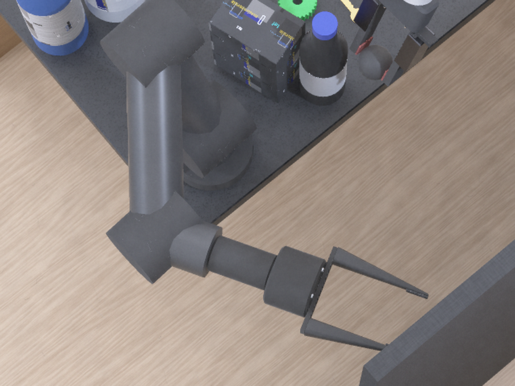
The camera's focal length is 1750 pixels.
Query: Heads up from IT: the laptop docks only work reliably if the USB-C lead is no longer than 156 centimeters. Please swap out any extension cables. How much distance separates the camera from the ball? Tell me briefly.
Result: About 210 centimeters from the camera.
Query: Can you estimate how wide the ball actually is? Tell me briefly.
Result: Probably around 4 centimeters.
